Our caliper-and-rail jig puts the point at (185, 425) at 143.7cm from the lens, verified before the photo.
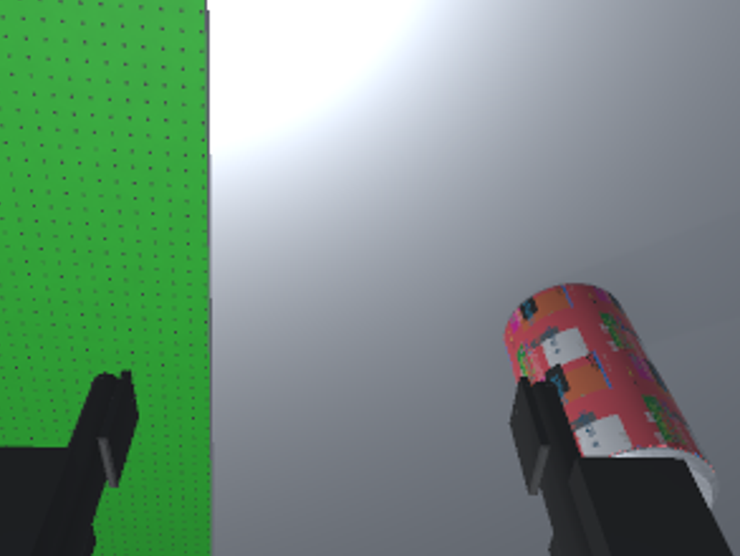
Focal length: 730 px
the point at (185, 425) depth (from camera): 143.7cm
